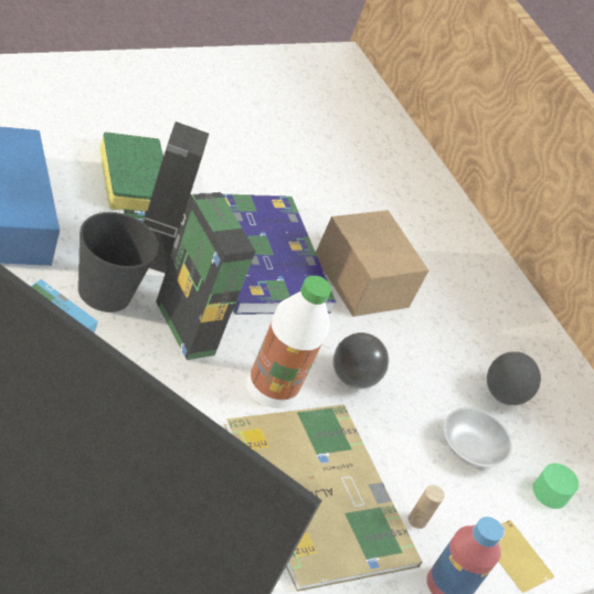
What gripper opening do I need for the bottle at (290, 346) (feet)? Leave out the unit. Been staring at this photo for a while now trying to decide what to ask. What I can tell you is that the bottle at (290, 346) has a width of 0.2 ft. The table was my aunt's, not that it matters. 0.2
